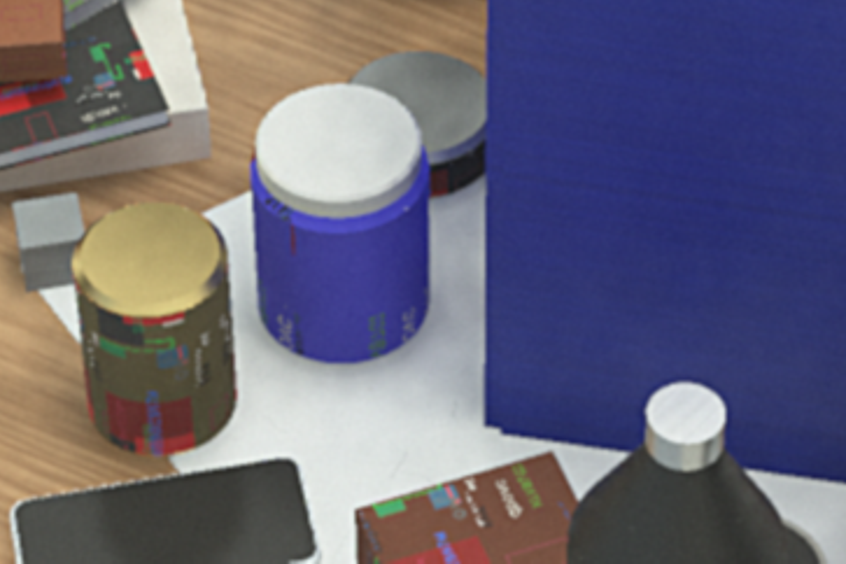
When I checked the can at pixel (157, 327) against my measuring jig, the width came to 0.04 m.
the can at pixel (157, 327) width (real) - 0.04 m.
